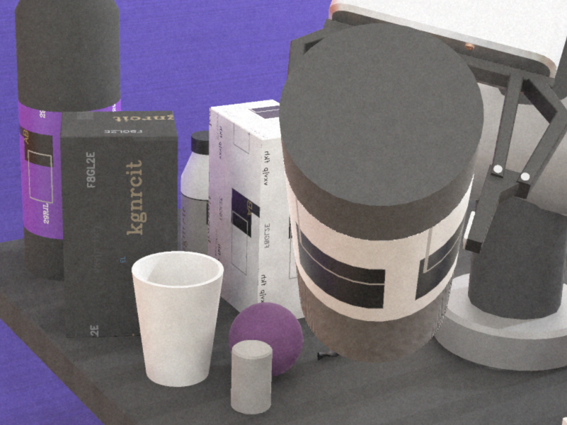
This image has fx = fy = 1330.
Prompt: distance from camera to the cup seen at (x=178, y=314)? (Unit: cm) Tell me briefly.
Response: The camera is 96.9 cm from the cup seen at (x=178, y=314).

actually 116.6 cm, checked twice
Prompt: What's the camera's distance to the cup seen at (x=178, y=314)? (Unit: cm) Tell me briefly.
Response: Based on your figure, 116.6 cm.

